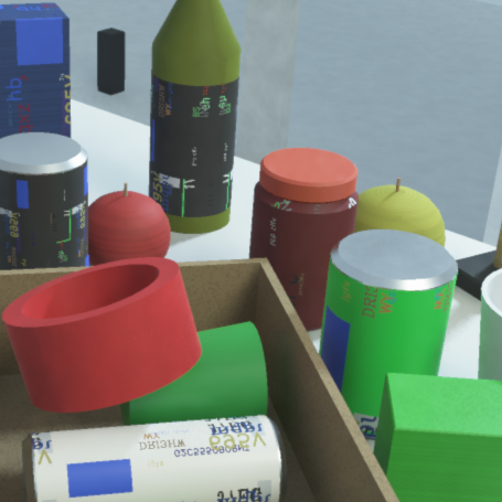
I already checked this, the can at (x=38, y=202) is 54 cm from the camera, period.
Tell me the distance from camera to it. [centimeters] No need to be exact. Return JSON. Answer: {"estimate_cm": 54}
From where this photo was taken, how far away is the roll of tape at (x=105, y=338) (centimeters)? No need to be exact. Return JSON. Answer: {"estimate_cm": 42}
